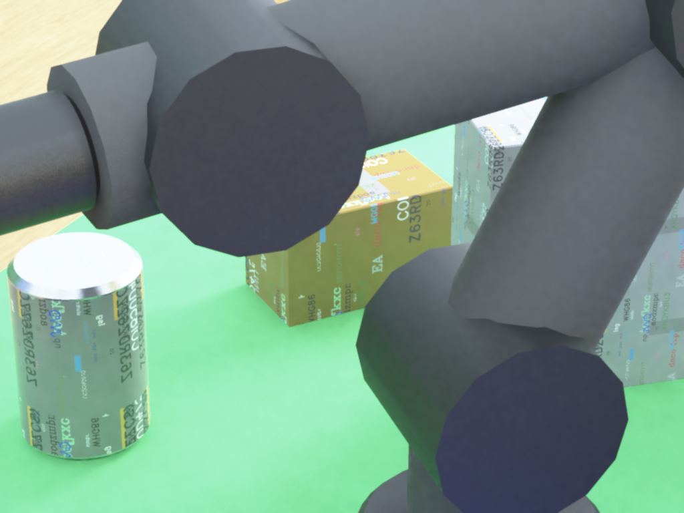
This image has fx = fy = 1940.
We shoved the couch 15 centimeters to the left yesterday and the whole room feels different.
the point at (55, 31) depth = 404 centimeters
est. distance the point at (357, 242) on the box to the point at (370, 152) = 24 centimeters
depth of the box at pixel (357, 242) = 121 centimeters
